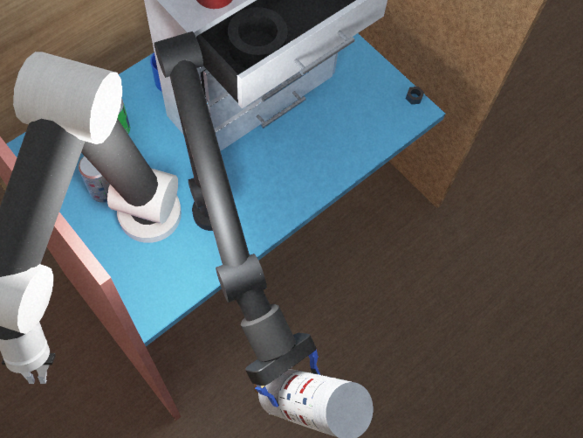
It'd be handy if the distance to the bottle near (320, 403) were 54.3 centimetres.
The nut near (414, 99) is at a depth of 178.9 centimetres.
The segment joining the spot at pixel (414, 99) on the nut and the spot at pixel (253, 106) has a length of 41.4 centimetres.
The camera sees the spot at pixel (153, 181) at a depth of 145 centimetres.
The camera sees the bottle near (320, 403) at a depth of 113.4 centimetres.
